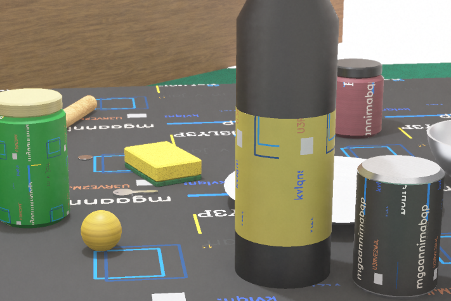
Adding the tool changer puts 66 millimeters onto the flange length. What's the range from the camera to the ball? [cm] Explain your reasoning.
Actual size ~ 3.8 cm
Opposite edges: (86, 245), (115, 216)
Size in pixels = sqrt((115 - 86)**2 + (245 - 216)**2) = 41 px
Focal length ~ 970 px
Depth = focal length * actual size / size in pixels = 970 * 3.8 / 41 = 89.9 cm
